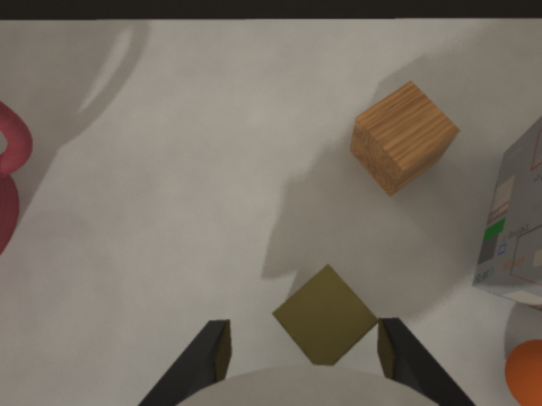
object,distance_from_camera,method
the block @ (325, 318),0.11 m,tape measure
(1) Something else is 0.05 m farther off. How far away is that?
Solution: 0.16 m
